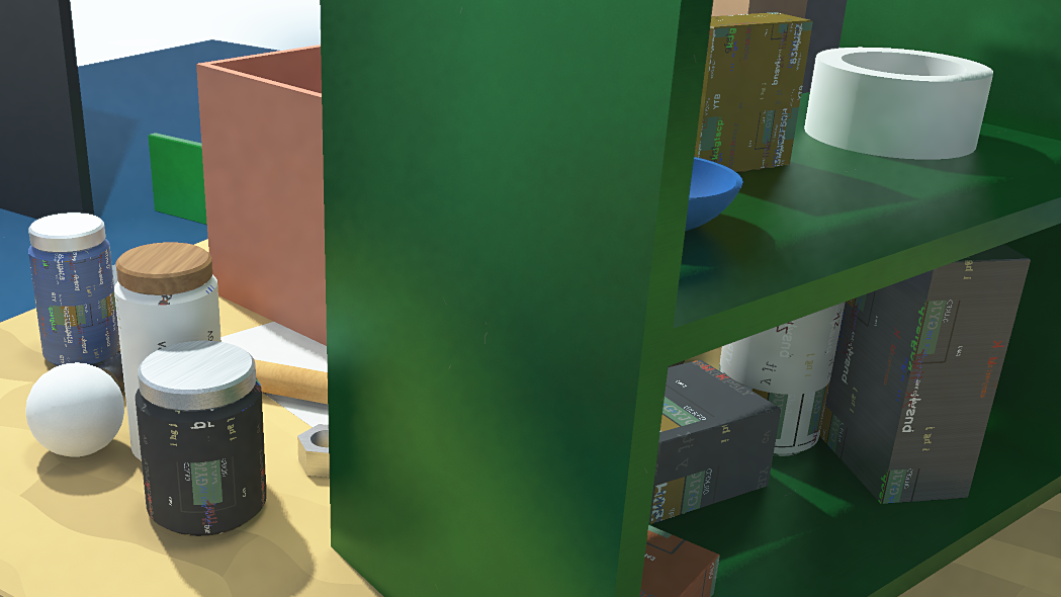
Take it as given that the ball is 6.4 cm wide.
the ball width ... 6.4 cm
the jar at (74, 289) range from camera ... 88.2 cm
